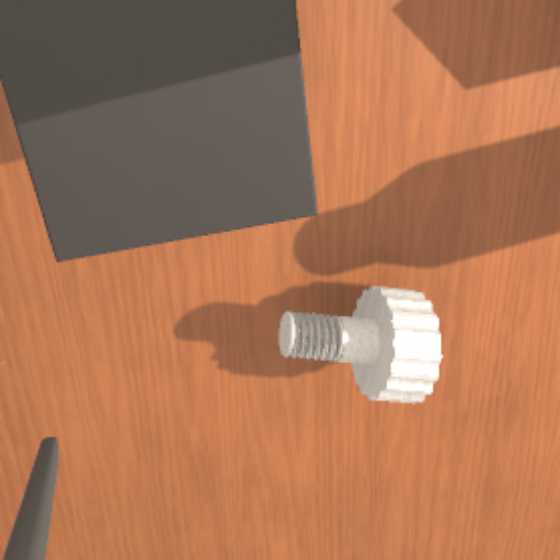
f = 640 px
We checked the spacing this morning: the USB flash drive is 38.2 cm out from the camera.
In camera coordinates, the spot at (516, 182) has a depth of 29.5 cm.
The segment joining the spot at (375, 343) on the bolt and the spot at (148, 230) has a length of 14.7 cm.
